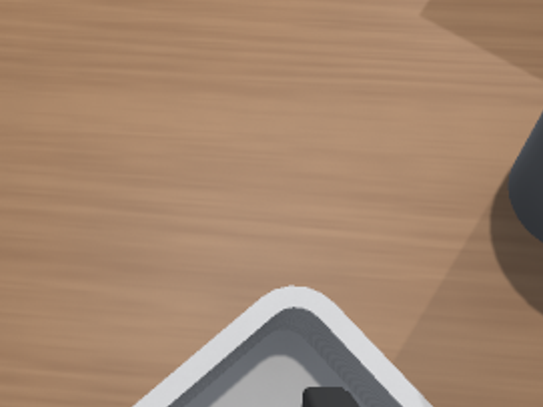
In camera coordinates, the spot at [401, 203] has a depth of 32.6cm.
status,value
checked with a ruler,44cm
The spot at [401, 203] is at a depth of 44cm.
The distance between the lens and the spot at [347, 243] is 42.8cm.
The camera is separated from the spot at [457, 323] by 41.7cm.
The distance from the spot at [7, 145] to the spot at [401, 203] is 24.1cm.
